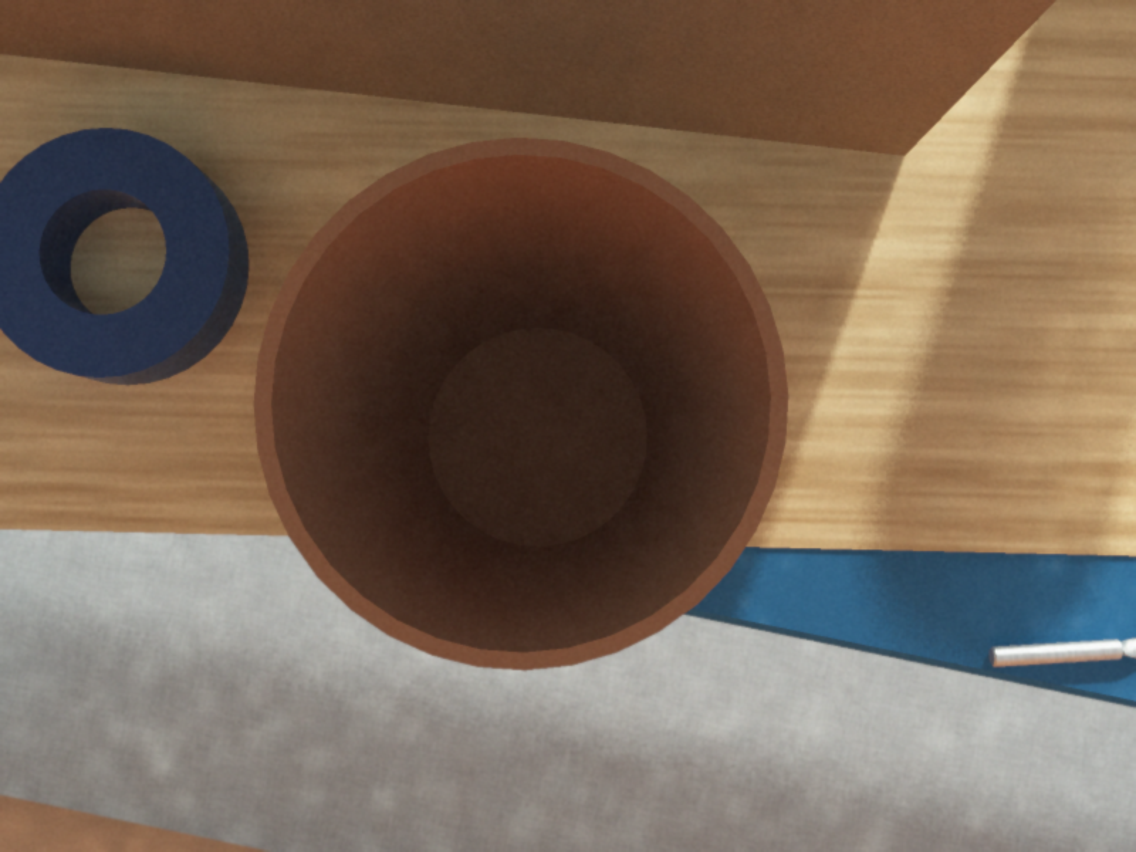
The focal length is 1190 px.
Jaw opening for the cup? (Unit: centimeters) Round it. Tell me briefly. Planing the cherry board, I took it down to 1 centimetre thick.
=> Close to 9 centimetres.
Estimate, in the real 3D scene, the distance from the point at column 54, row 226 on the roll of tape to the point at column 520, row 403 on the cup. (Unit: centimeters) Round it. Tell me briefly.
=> Straight line: 13 centimetres.
